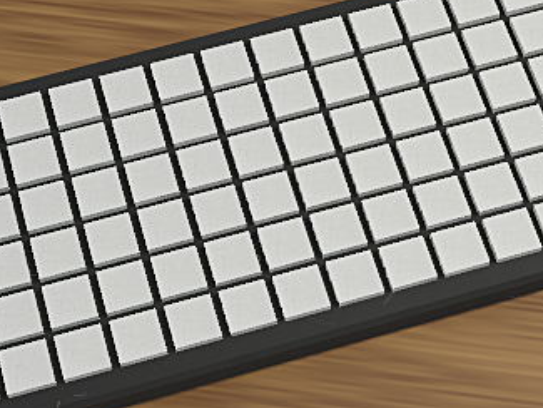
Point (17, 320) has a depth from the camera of 19.9 in.
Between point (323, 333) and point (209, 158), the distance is 3 in.
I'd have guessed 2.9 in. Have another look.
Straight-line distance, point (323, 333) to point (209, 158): 3 in.
